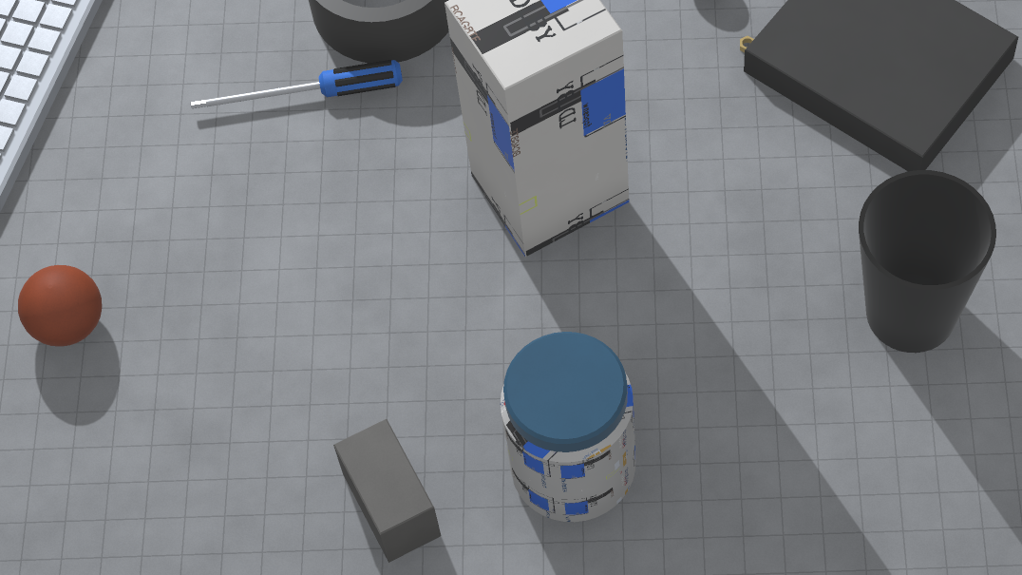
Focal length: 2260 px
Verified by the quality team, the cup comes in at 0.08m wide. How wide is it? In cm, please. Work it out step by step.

True span ≈ 8.0 cm (your figure)
Answer: 8.0 cm
